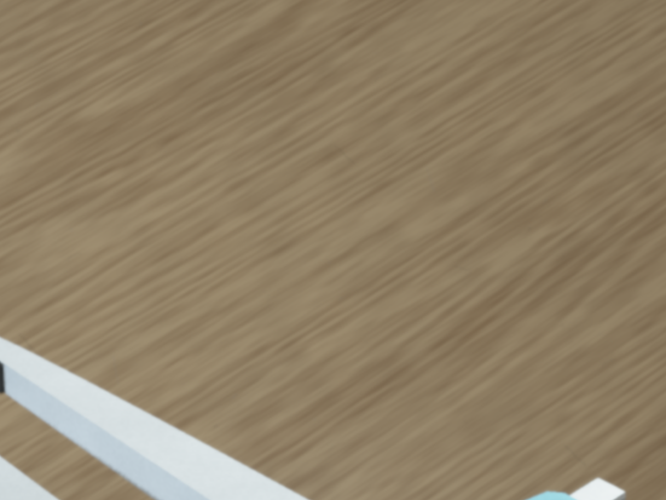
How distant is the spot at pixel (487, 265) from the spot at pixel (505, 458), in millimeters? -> 188 millimeters
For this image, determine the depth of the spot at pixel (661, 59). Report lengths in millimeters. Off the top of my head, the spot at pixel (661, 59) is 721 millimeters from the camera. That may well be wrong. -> It's 1522 millimeters away.
